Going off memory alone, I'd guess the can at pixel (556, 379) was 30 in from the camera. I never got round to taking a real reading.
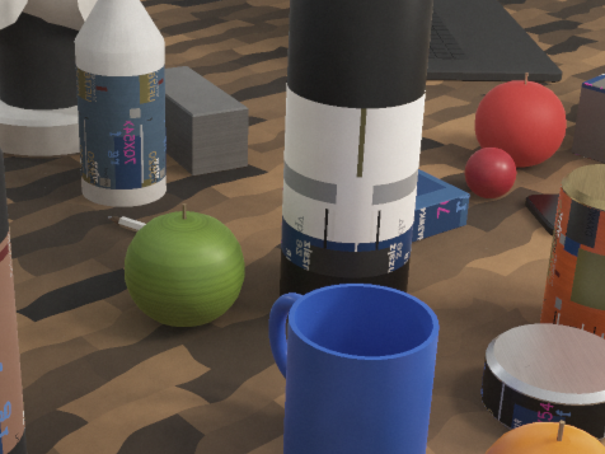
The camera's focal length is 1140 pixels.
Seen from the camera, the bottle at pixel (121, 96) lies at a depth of 34.4 in.
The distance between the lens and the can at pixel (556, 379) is 25.3 in.
